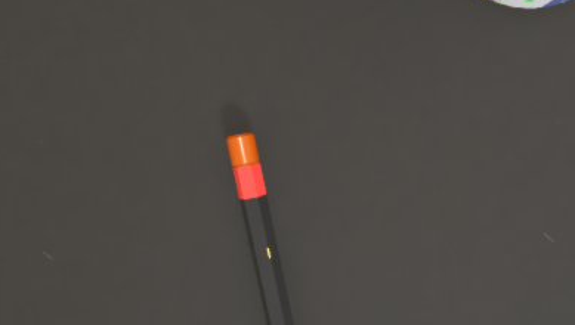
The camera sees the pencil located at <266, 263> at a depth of 23.4 centimetres.
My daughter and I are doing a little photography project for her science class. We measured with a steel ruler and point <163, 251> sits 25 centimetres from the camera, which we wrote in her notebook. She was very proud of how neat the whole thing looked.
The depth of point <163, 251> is 25 centimetres.
